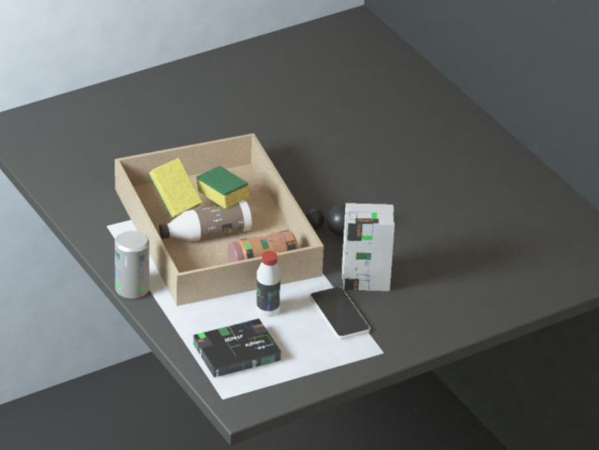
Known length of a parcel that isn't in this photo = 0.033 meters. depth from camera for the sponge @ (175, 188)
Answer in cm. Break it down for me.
True size ≈ 10.3 cm
Opposite edges: (163, 165), (187, 211)
Size in pixels = √((187 − 163)² + (211 − 165)²) = 52 px
Focal length ≈ 2390 px
Distance from the camera = focal length × true size / size in pixels = 2390 × 10.3 / 52 = 473.4 cm
